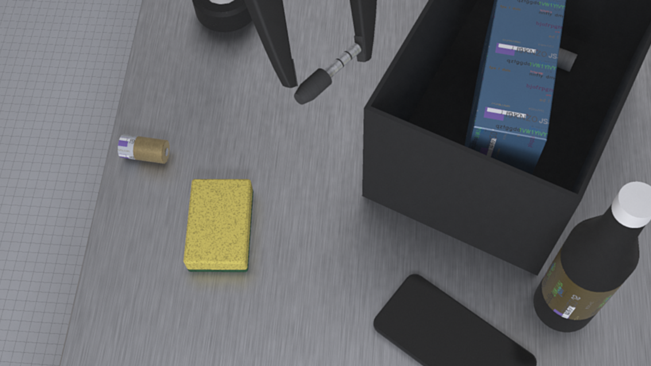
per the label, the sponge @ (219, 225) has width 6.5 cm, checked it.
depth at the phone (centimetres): 76.4
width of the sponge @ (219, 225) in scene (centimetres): 6.5
